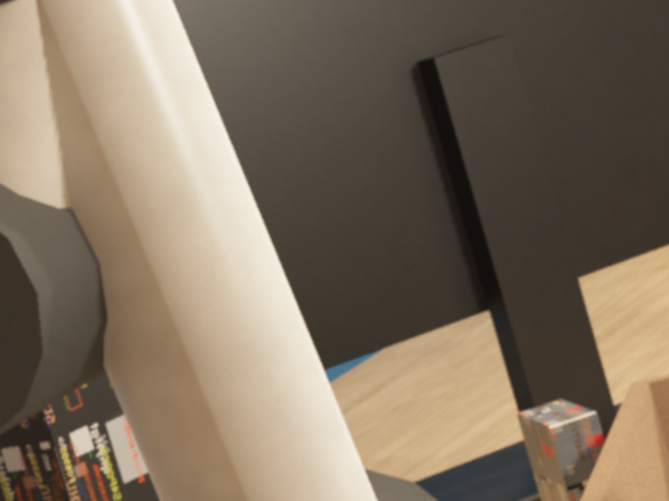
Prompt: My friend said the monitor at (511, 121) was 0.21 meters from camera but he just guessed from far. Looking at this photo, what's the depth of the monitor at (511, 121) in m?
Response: 1.88

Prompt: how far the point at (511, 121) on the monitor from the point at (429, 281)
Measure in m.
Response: 0.11

